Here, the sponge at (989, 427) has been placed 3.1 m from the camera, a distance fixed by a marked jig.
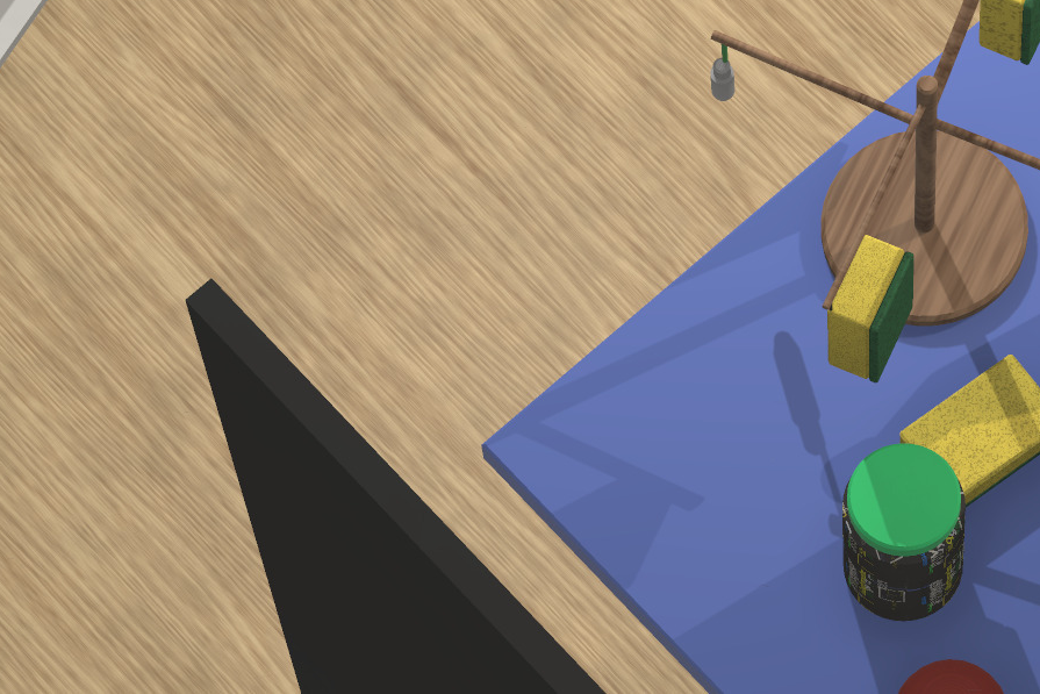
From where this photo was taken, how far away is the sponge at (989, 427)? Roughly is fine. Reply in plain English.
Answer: Along the camera's viewing axis, the sponge at (989, 427) is 3.1 m out.
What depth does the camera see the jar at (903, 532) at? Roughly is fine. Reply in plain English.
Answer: The jar at (903, 532) is at a depth of 3 m.
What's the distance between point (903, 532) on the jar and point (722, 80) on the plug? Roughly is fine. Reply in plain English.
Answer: The 3D distance between point (903, 532) on the jar and point (722, 80) on the plug comes to 0.3 m.
